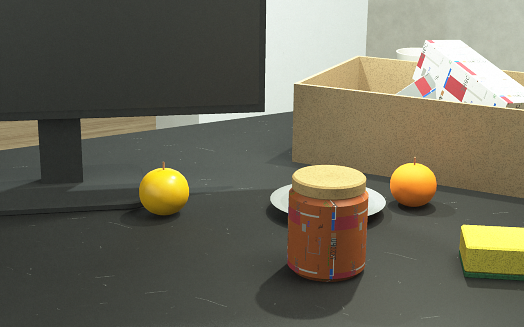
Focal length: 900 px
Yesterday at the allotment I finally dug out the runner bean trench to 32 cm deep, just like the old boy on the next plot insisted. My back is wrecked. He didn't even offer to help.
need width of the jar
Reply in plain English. For the jar, the width is 8.3 cm.
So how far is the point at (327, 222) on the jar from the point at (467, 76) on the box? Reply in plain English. As the crow flies, the point at (327, 222) on the jar to the point at (467, 76) on the box is 47.1 cm.
